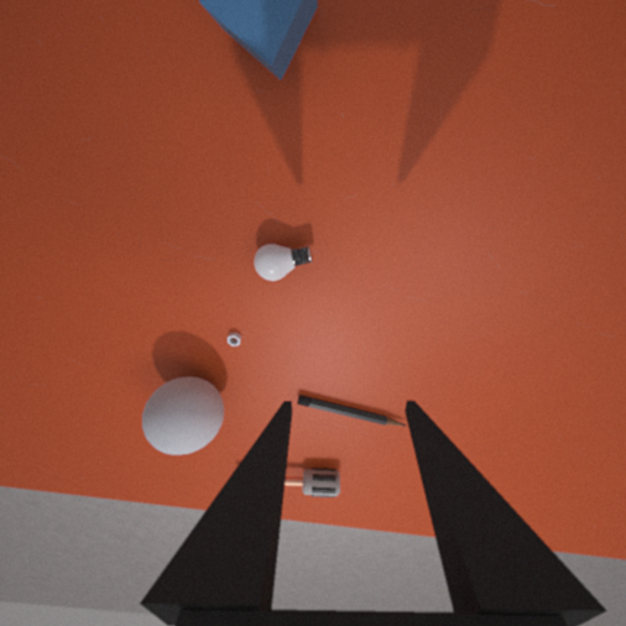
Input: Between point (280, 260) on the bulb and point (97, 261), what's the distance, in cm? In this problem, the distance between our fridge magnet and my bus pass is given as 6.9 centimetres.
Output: 13.6
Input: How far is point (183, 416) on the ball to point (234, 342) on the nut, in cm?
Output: 6.6
